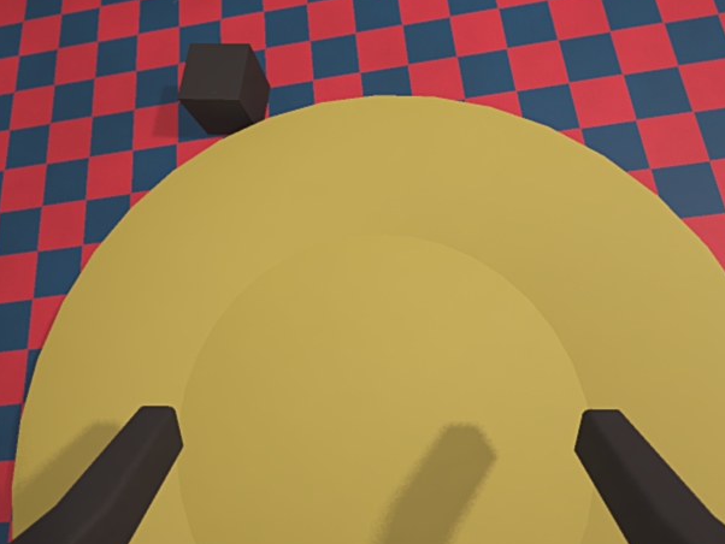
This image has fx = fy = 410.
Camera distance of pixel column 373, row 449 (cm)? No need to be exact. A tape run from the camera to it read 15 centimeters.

15 centimeters.

